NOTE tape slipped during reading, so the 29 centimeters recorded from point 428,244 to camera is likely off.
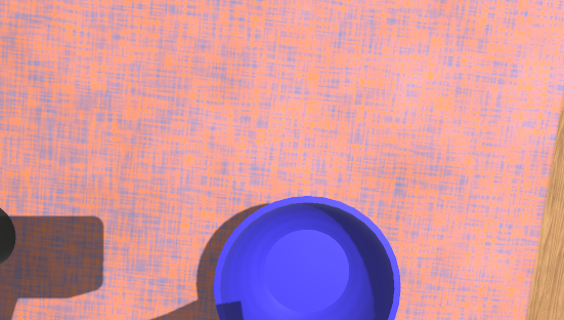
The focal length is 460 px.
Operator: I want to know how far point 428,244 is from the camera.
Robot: Close to 23.8 centimeters.
